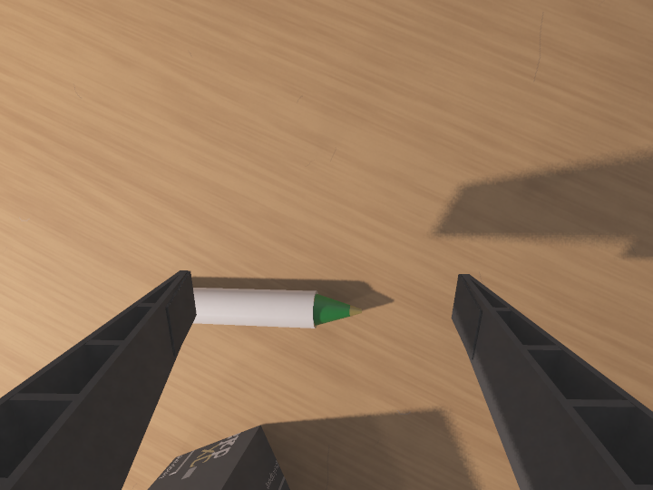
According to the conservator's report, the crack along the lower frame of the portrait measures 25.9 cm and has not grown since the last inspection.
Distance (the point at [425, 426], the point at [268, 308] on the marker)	8.6 cm
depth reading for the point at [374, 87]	17.6 cm
